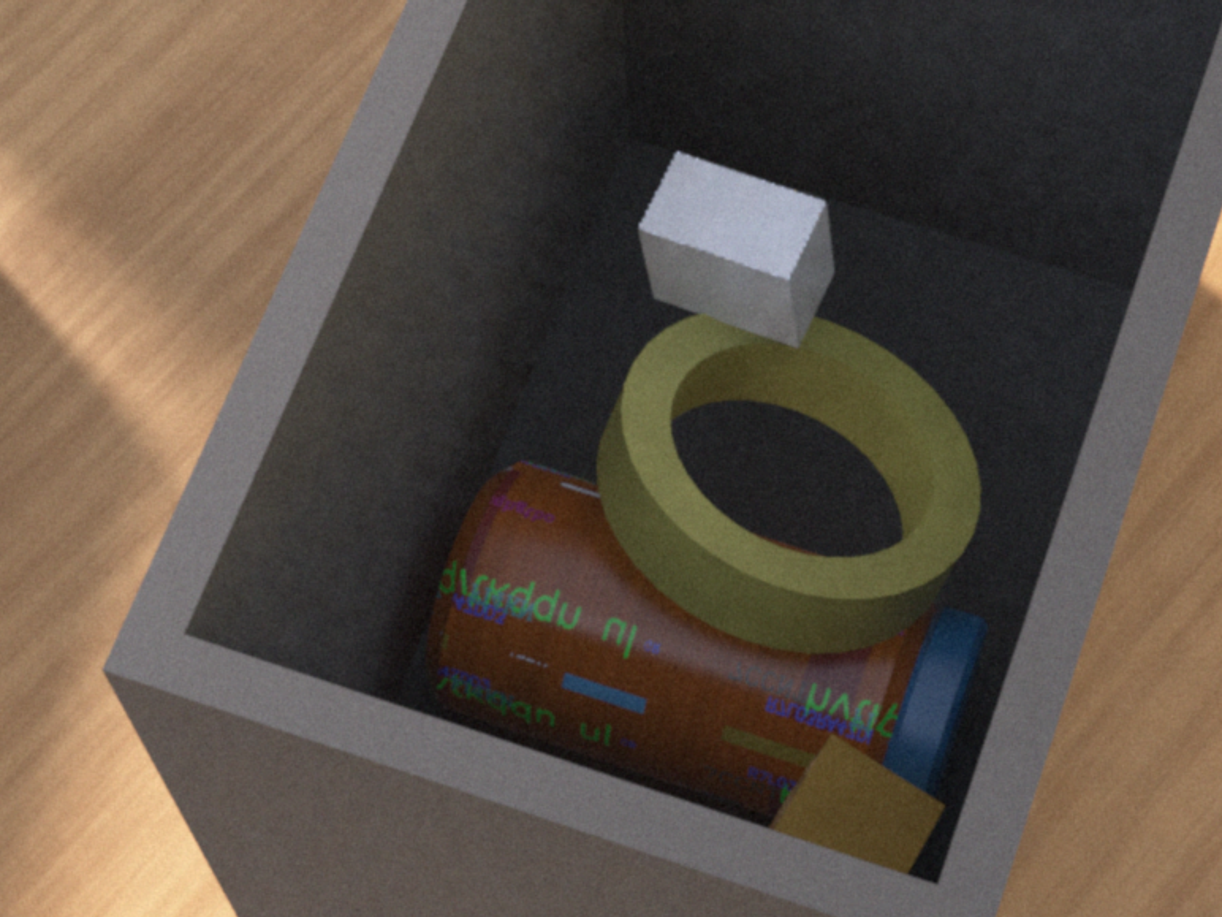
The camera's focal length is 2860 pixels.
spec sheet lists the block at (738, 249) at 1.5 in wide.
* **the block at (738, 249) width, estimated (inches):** 1.5
